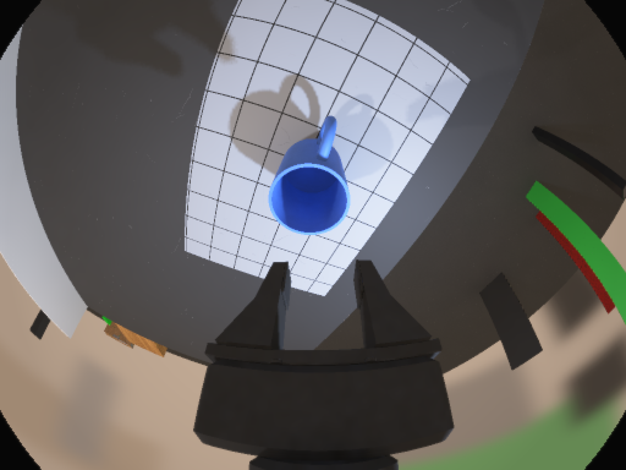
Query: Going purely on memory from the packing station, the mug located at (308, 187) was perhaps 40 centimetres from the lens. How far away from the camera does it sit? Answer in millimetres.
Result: 278 millimeters.
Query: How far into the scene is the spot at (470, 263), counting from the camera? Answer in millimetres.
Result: 1542 millimeters.
